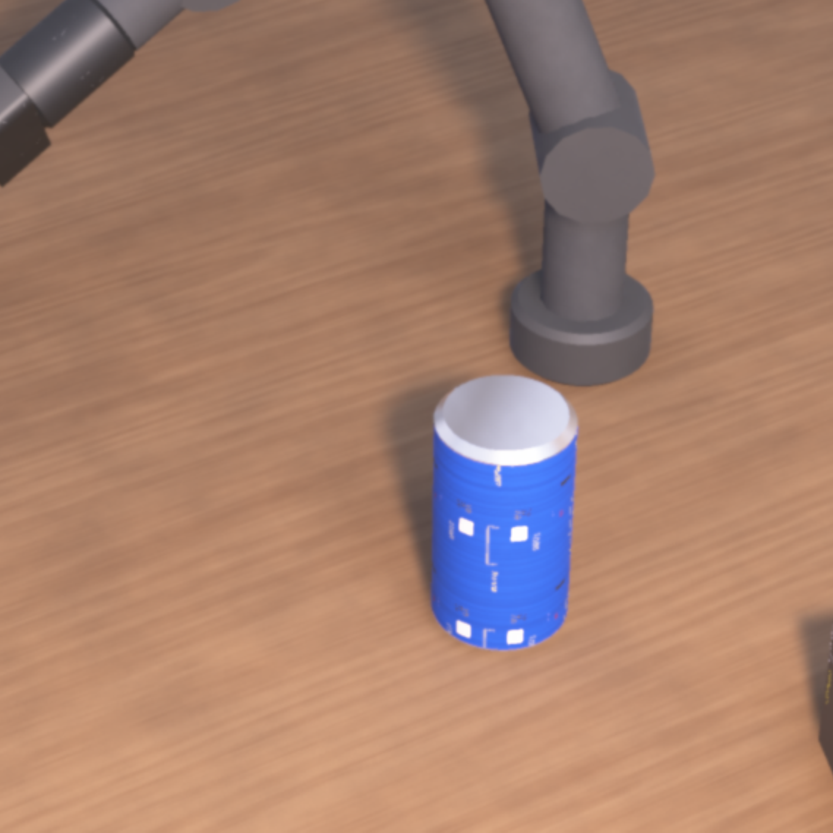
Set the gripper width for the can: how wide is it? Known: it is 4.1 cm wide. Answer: 4.1 cm
